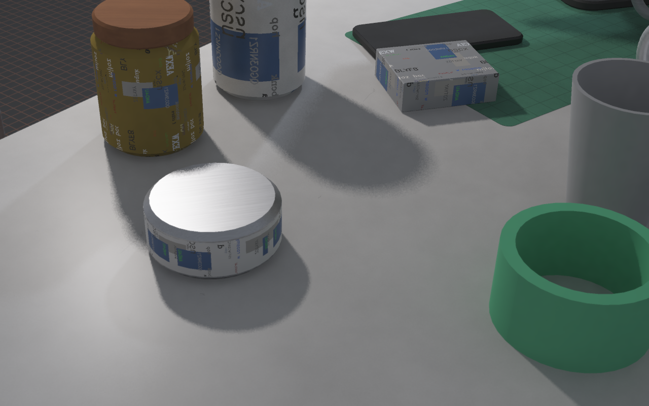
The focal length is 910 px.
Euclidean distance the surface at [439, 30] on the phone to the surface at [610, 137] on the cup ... 32.6 centimeters
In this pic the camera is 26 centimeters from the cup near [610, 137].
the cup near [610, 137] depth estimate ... 26 centimeters
